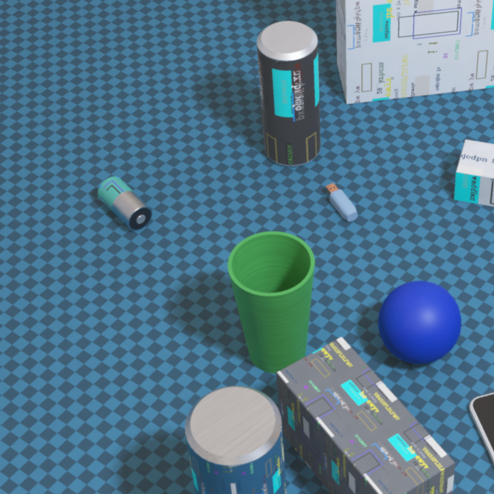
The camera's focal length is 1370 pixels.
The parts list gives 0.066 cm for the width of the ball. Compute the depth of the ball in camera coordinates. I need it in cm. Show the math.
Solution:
0.066 cm can't be right, so I'll go by the picture.
True size ≈ 6.6 cm
Edge pixels: (378, 318), (460, 325)
Apparent size = sqrt((460 - 378)^2 + (325 - 318)^2) = 82 px
Depth = focal length * true size / apparent size = 1370 * 6.6 / 82 = 110.3 cm
